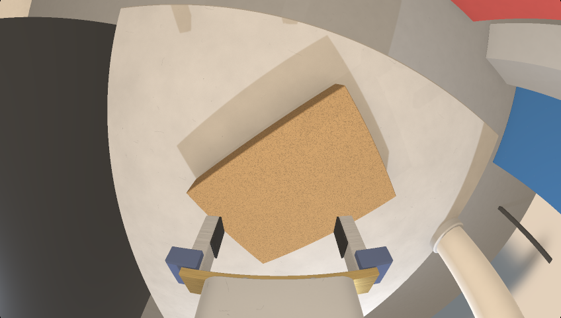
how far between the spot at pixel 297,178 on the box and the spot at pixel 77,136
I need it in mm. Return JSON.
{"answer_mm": 527}
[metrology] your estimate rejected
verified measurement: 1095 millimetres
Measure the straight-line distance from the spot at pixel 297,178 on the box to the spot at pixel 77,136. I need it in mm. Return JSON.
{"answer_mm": 1095}
